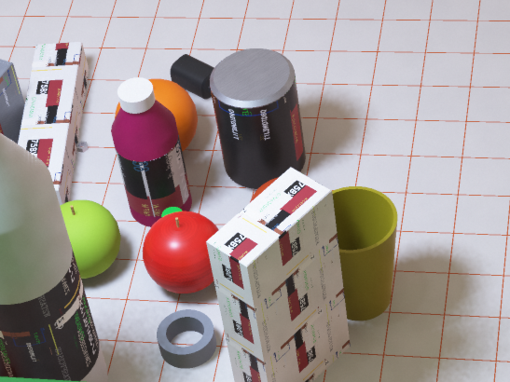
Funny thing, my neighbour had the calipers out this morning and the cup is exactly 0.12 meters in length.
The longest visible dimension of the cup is 0.12 meters.
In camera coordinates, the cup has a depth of 1.54 meters.
